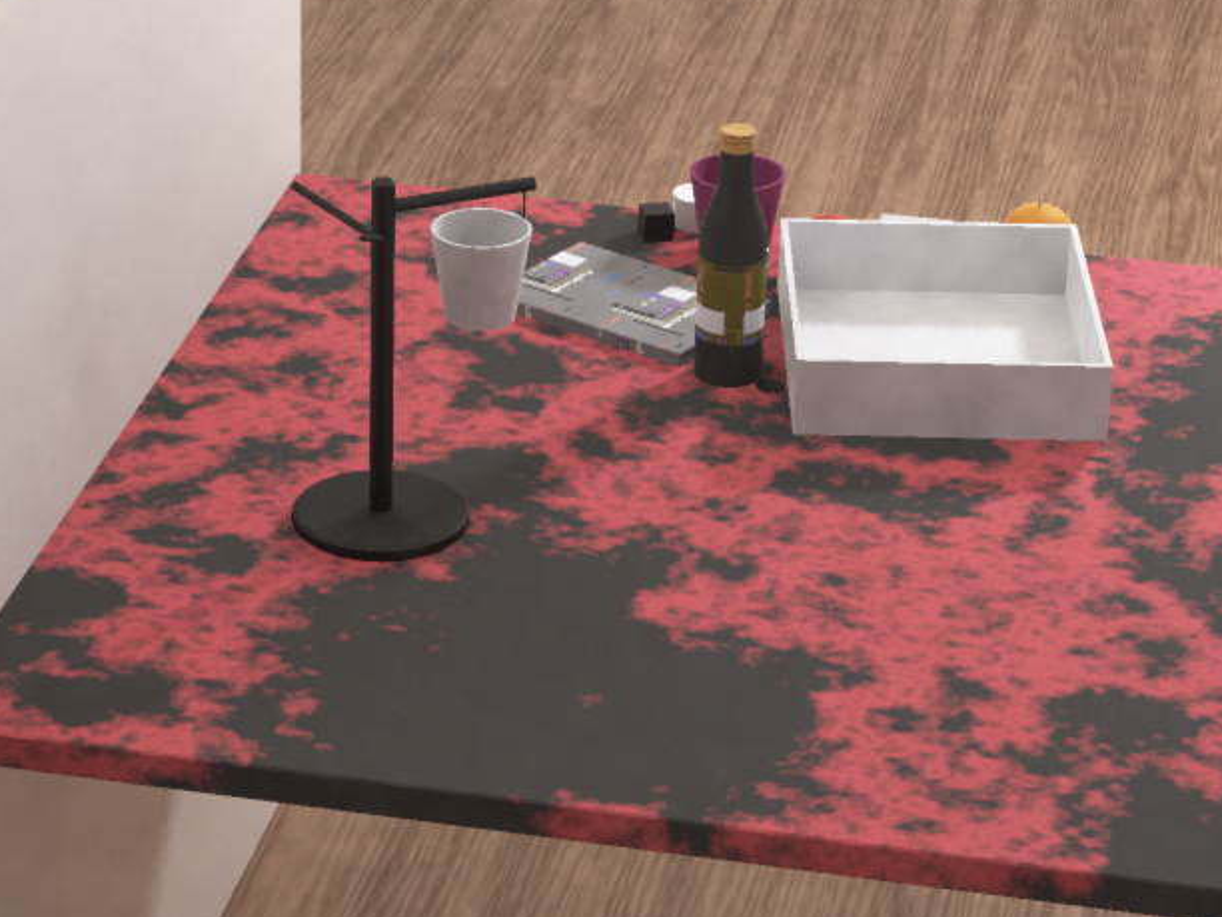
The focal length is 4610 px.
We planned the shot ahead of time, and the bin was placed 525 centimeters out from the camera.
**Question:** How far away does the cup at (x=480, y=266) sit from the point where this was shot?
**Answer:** 466 centimeters.

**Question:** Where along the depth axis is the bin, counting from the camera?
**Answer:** 525 centimeters.

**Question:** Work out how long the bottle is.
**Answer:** 30 centimeters.

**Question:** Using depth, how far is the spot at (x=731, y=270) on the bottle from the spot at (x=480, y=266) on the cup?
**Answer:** 48 centimeters.

